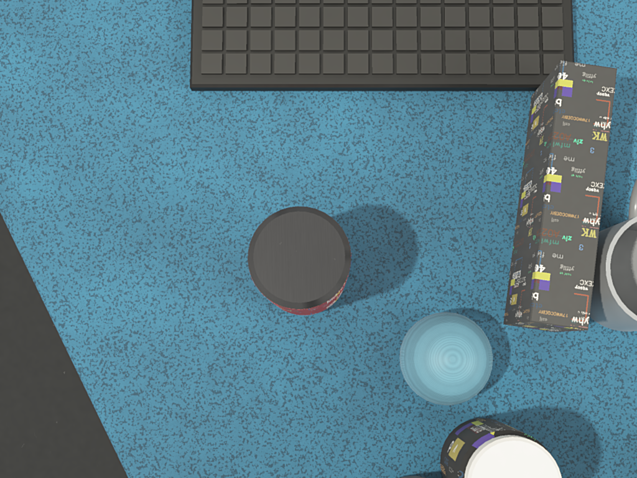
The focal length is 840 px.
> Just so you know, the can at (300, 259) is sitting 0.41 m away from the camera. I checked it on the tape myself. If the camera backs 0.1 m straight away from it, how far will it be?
0.51 m.
